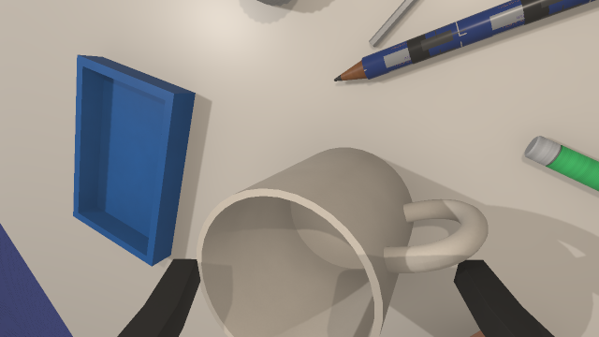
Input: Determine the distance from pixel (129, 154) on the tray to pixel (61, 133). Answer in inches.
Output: 3.9 in
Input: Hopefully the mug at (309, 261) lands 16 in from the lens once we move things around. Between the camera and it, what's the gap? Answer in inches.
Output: 8.7 in
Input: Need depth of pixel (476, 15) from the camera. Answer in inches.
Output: 6.2 in
